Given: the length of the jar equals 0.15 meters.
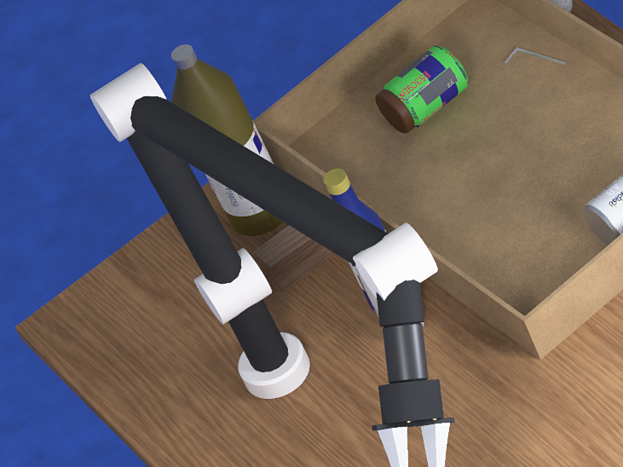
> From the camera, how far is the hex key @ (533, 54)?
5.76 meters
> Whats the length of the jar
0.15 meters
